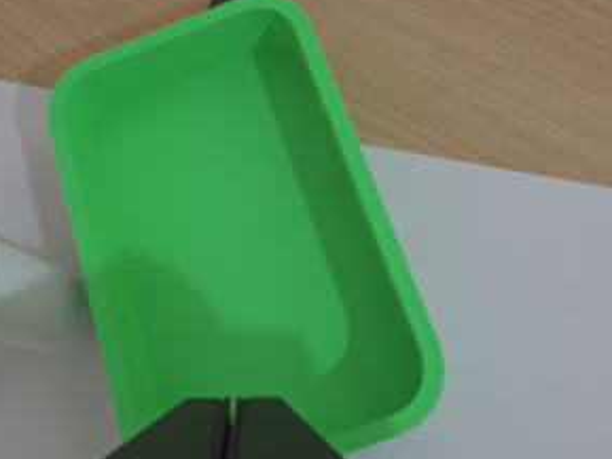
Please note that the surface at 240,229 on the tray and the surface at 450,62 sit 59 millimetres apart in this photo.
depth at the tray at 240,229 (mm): 137
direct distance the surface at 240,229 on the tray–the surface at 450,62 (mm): 59
